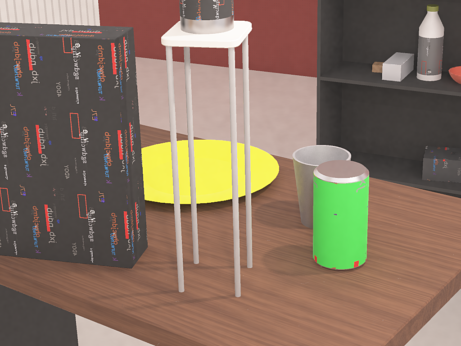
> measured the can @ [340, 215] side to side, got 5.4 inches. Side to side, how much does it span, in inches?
5.4
